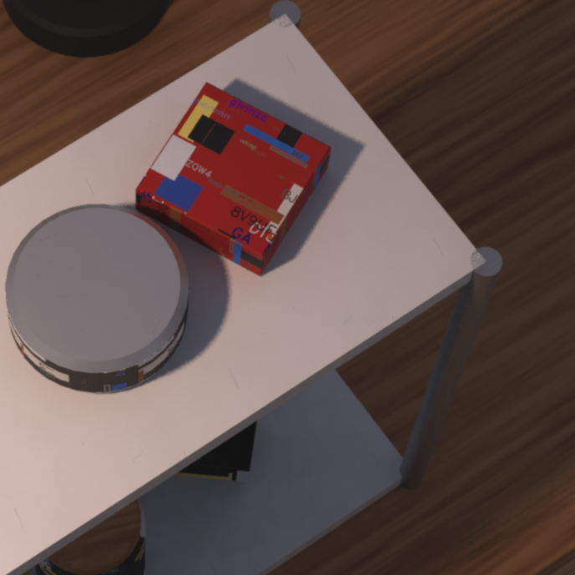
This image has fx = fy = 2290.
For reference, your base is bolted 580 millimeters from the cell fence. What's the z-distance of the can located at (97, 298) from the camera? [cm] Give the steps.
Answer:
True span ≈ 8.4 cm
Opposite edges: (6, 298), (188, 298)
Span in the image = 188 − 6 = 182 px
Distance from the camera = focal length × true span / span in the image = 2290 × 8.4 / 182 = 105.7 cm
